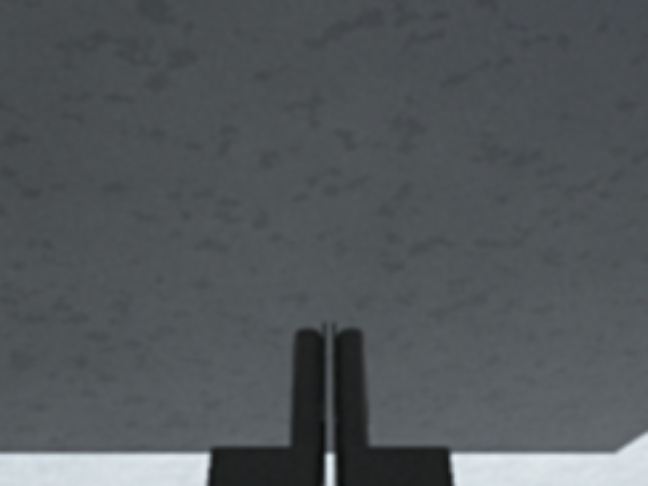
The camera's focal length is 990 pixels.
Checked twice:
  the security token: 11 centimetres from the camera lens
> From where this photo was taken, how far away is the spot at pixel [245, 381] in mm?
459 millimetres
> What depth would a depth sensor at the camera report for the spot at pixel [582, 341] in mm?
473 millimetres
